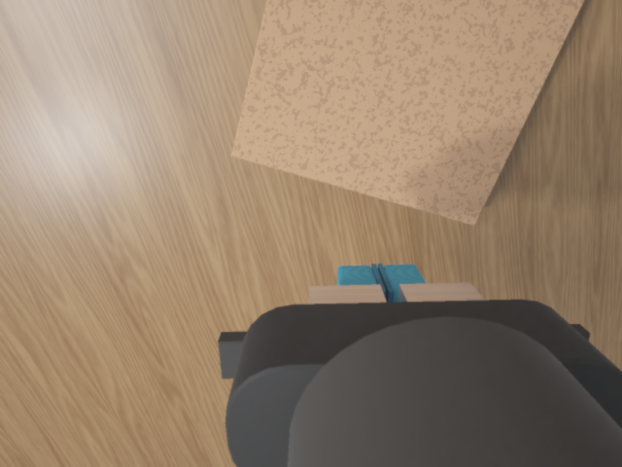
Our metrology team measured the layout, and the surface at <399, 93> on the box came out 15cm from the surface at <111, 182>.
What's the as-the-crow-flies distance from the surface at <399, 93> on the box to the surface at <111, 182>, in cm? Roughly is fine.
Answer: 15cm
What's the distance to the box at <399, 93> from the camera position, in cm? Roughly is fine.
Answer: 18cm
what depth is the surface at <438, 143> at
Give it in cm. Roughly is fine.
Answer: 19cm
